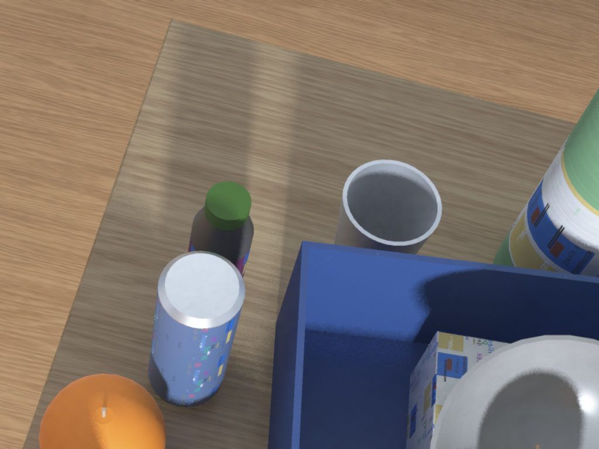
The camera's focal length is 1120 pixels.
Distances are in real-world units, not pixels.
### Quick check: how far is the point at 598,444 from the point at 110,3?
57.7 inches.

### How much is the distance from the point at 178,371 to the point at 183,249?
5.5 inches.

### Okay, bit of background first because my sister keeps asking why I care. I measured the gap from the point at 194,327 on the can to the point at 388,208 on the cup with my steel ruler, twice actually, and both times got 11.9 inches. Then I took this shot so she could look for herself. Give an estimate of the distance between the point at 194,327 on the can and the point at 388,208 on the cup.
11.9 inches.

